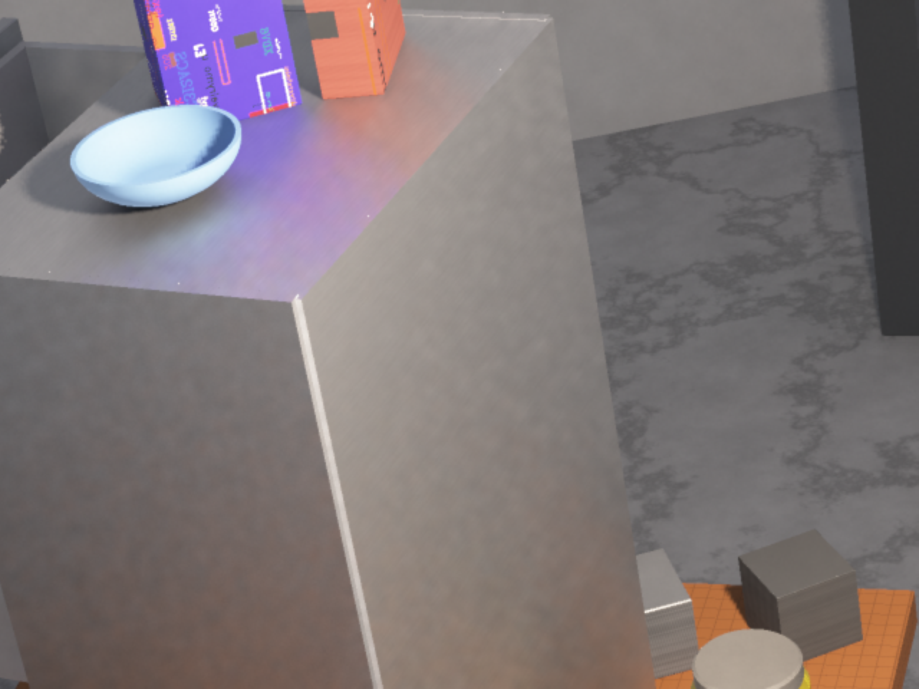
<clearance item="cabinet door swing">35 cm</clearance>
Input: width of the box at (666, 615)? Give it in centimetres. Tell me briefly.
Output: Maybe 3 cm.
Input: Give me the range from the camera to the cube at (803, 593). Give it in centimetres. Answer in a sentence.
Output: I'd estimate 196 cm.
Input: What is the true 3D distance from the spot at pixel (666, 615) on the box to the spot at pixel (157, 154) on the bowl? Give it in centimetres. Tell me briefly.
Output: Close to 53 cm.
